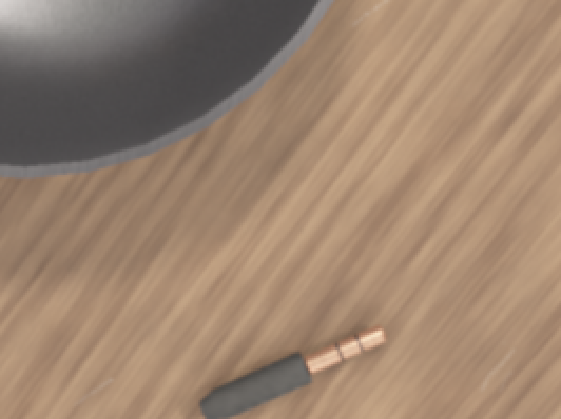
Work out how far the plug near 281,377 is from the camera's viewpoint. That's 29 cm.
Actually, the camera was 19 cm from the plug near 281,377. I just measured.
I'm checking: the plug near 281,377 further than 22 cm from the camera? No
